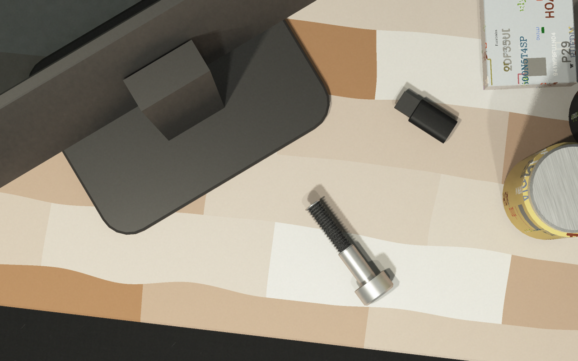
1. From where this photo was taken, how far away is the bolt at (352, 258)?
Looks like 1.42 m.
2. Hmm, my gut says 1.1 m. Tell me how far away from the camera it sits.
Somewhere near 1.42 m.
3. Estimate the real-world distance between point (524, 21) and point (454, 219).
Around 0.18 m, point to point.
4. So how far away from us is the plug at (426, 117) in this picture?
Looks like 1.43 m.
